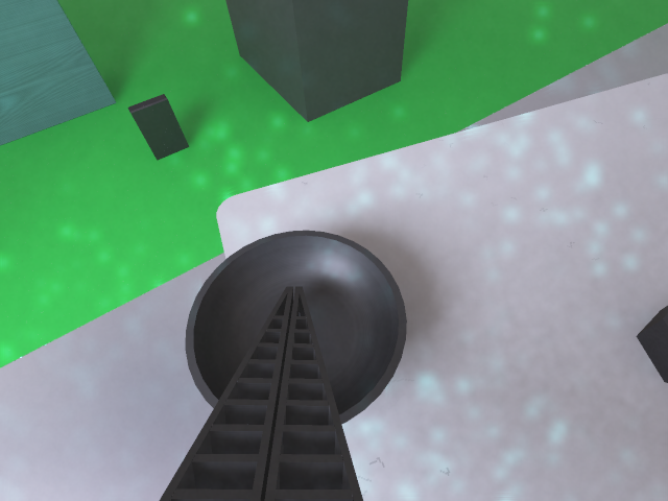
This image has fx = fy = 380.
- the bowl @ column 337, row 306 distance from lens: 0.166 m
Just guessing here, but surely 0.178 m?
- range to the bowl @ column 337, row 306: 0.166 m
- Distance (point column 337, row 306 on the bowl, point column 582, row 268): 0.114 m
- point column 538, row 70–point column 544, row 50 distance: 0.171 m
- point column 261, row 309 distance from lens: 0.167 m
